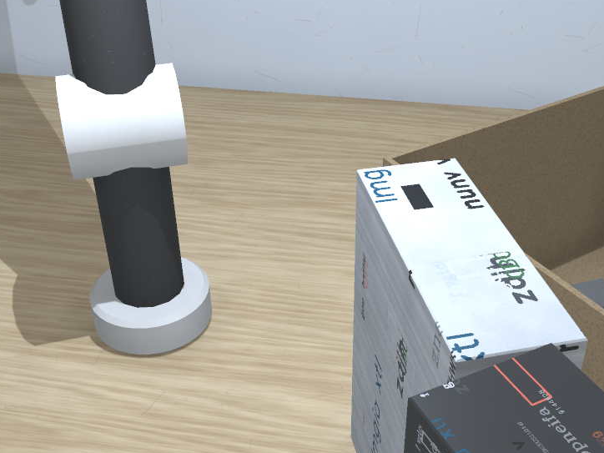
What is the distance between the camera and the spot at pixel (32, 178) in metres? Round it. About 0.88 metres.
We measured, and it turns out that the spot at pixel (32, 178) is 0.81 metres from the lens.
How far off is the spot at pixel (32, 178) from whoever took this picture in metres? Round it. 0.81 metres.
